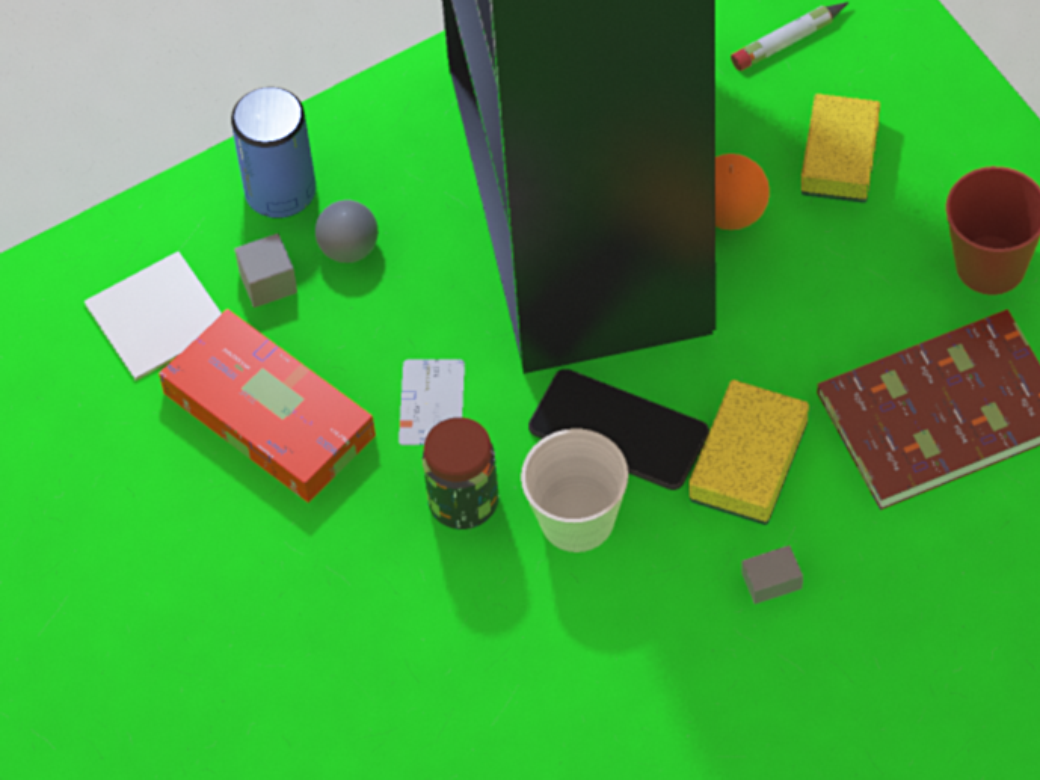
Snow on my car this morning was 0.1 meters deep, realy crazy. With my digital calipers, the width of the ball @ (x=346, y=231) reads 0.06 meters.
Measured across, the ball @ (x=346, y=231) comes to 0.06 meters.
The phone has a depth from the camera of 3.45 meters.
